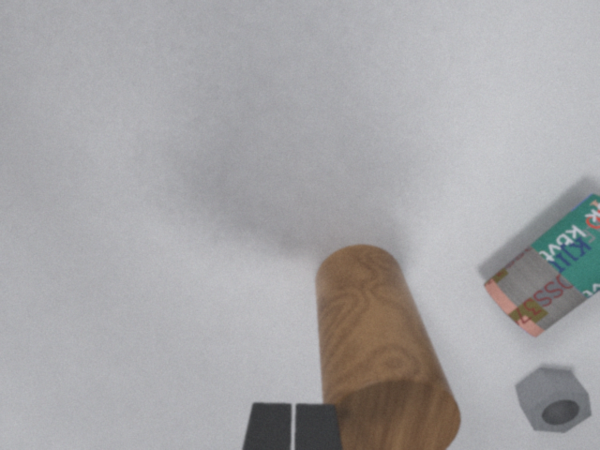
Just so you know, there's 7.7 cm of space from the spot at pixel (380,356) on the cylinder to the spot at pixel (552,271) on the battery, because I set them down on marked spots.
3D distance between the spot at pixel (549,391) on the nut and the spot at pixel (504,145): 11.3 cm.
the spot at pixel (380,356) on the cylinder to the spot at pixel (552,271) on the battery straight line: 7.7 cm.
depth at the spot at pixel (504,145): 14.5 cm.
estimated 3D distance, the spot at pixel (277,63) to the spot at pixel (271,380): 13.9 cm.
